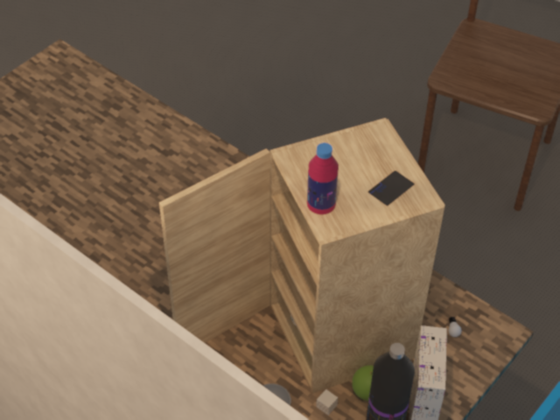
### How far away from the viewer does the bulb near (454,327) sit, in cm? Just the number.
254

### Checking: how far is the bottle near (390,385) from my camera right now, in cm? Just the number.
220

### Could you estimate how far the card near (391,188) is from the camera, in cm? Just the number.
213

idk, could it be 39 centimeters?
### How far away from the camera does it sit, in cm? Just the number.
213

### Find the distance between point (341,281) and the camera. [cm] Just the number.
216

